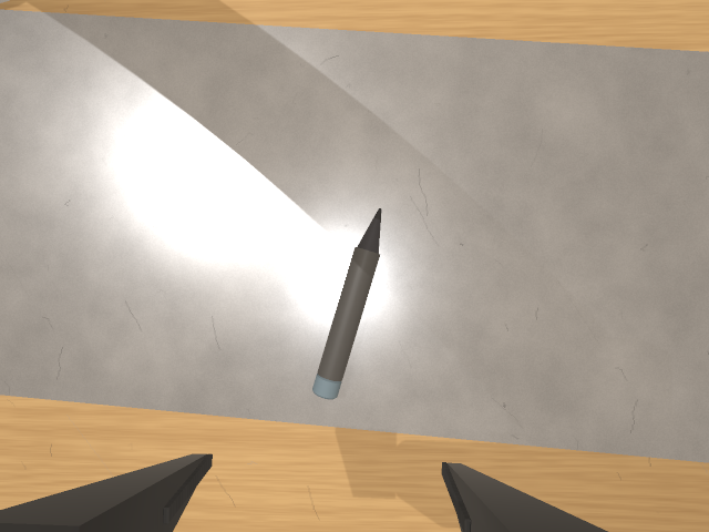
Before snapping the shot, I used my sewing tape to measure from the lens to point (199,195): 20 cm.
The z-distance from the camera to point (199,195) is 20 cm.
